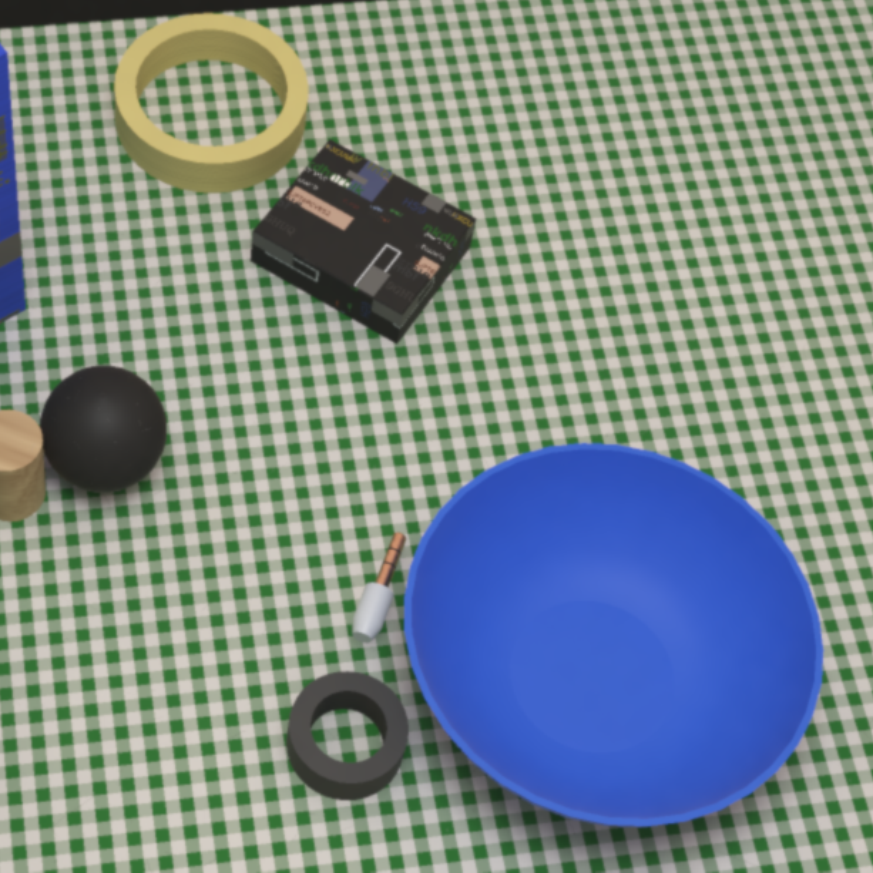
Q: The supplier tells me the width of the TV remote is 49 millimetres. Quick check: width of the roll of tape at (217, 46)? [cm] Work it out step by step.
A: Depth ~ 108.1 cm
Edges: (114, 103), (306, 103)
Size in pixels = 306 - 114 = 192 px
Focal length ~ 2180 px
Physical size = depth * size in pixels / focal length = 108.1 * 192 / 2180 = 9.5 cm
